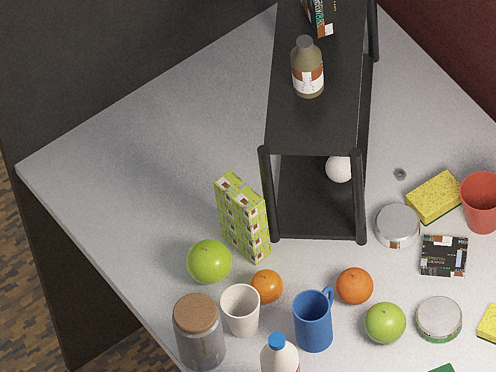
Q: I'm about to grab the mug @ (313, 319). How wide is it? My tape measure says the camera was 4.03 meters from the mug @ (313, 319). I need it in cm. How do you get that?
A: Depth ≈ 403.0 cm (given)
Opposite edges: (293, 319), (331, 319)
Apparent size = 331 - 293 = 38 px
Focal length ≈ 2260 px
True size = depth · apparent size / focal length = 403.0 · 38 / 2260 = 6.8 cm
